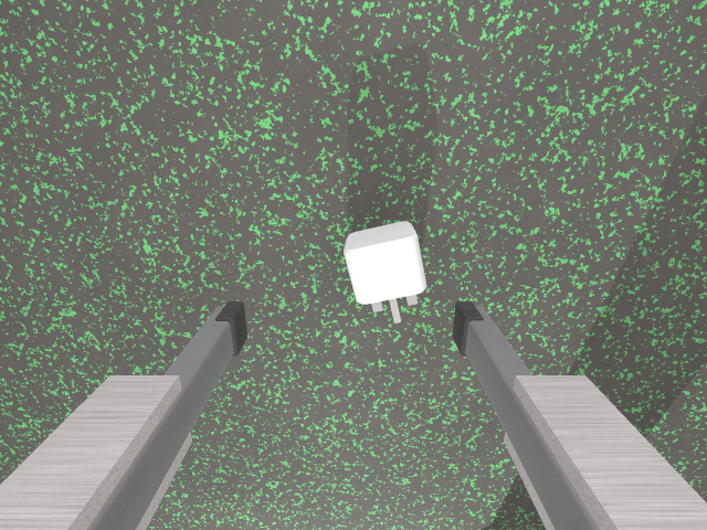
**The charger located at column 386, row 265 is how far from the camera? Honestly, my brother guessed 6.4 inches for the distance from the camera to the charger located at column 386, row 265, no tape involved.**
7.4 inches

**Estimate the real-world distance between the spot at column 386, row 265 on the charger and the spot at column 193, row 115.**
5.4 inches

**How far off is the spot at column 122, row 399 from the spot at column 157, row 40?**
7.4 inches

